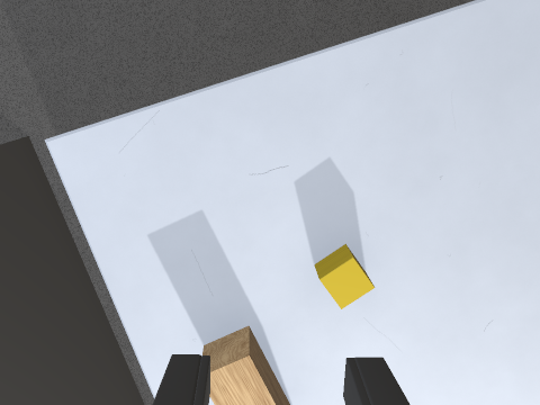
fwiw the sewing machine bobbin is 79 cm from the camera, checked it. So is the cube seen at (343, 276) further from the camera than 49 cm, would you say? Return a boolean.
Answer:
False
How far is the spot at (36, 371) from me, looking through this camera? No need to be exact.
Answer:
85 cm
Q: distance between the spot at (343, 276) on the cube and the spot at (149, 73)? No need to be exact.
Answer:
83 cm
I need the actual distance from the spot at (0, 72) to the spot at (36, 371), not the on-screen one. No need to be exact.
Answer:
61 cm
